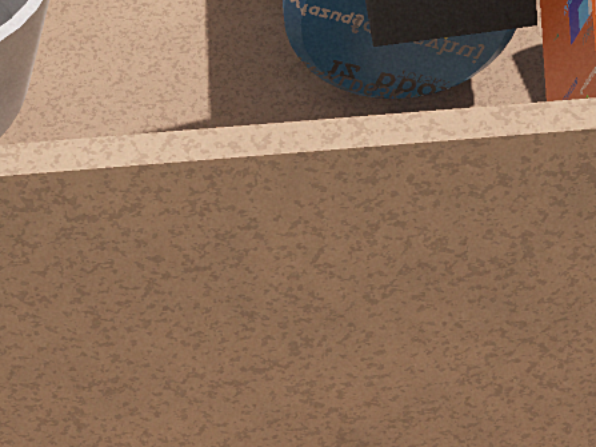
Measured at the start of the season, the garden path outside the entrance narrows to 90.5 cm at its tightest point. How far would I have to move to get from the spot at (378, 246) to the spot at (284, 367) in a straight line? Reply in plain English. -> Around 4.5 cm.
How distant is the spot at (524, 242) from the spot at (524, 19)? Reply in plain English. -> Close to 18.6 cm.
